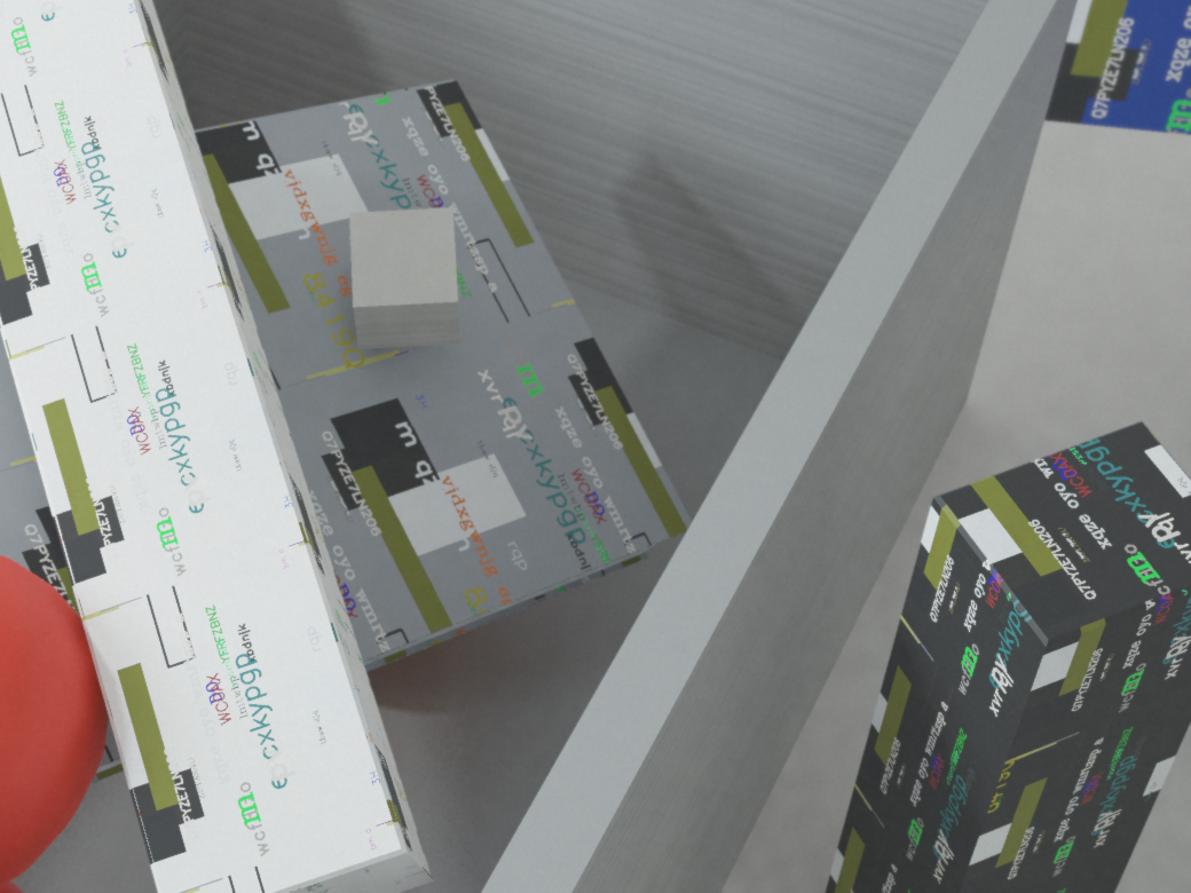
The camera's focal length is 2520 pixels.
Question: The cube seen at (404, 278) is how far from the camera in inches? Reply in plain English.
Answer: It's roughly 22.1 inches from the lens.

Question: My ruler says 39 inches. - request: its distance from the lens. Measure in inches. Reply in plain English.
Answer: It's 39 inches away.

